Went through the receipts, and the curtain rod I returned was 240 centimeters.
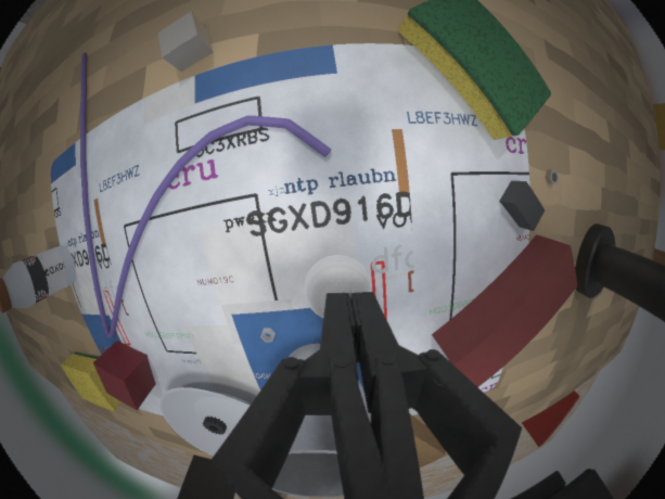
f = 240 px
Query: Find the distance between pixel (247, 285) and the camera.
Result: Around 16.2 centimeters.
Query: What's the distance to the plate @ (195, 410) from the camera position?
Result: Around 19.4 centimeters.
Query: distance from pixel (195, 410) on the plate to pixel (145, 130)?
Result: Around 27.7 centimeters.
